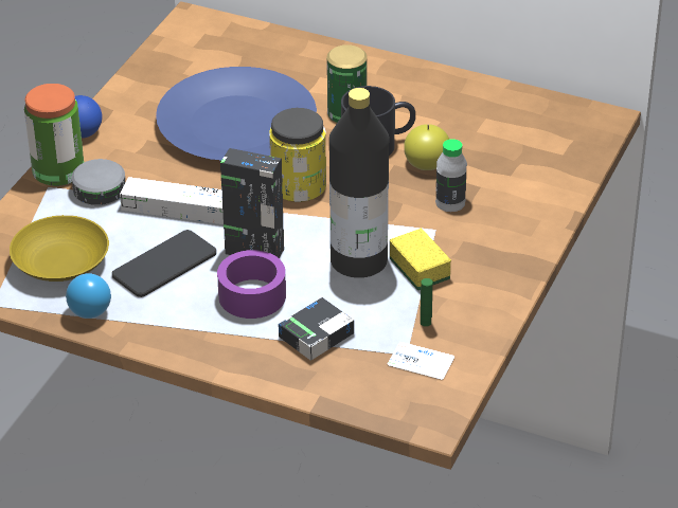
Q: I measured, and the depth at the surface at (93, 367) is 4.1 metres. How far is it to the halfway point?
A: It works out to 2.05 metres.
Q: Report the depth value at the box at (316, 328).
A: The box at (316, 328) has a depth from the camera of 2.94 metres.
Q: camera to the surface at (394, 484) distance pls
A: The surface at (394, 484) has a depth from the camera of 3.85 metres.
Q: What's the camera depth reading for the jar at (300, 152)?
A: The jar at (300, 152) has a depth from the camera of 3.14 metres.
